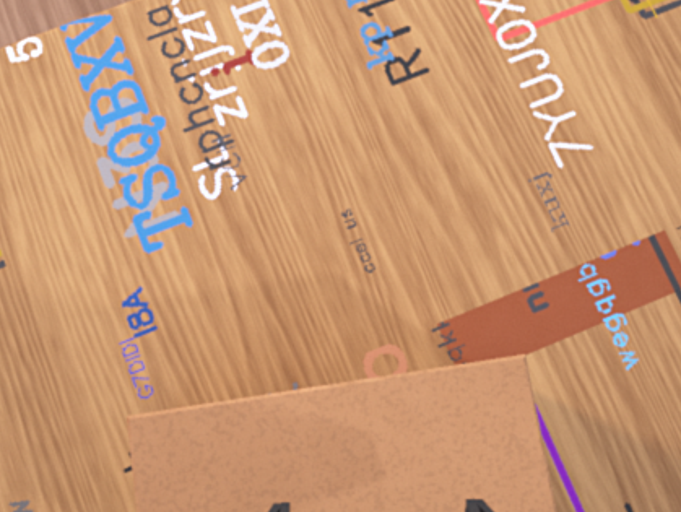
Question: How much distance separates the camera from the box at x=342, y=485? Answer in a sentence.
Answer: Along the camera's viewing axis, the box at x=342, y=485 is 18.2 cm out.

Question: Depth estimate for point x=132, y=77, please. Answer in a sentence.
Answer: The depth at point x=132, y=77 is 25.8 cm.

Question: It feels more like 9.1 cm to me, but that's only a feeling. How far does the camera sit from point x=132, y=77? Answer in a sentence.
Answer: Point x=132, y=77 is at a depth of 25.8 cm.

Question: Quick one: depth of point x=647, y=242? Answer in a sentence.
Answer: The z-distance from the camera to point x=647, y=242 is 25.6 cm.

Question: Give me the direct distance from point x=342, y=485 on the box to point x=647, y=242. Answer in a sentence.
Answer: The straight-line distance between point x=342, y=485 on the box and point x=647, y=242 is 13.6 cm.

